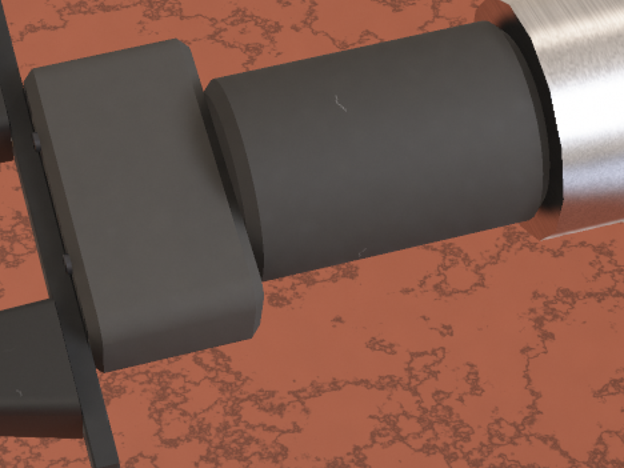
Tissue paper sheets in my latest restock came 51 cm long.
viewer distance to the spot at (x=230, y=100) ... 47 cm.
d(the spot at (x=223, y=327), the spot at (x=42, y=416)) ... 5 cm.
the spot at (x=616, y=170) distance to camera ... 48 cm.
